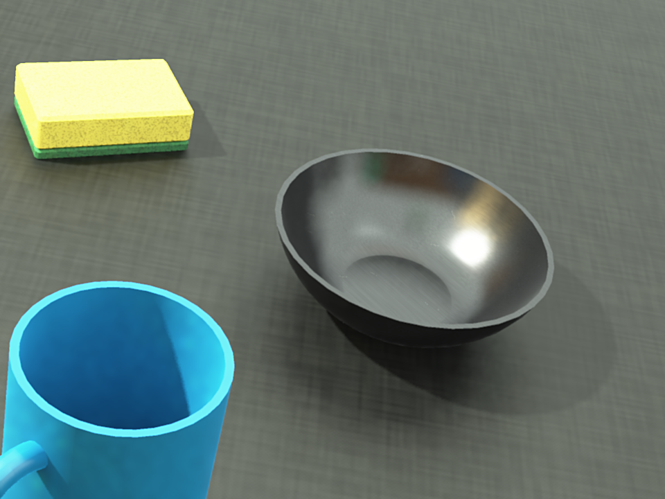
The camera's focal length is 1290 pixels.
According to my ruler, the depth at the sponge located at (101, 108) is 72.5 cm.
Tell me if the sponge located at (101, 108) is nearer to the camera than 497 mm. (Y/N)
N.
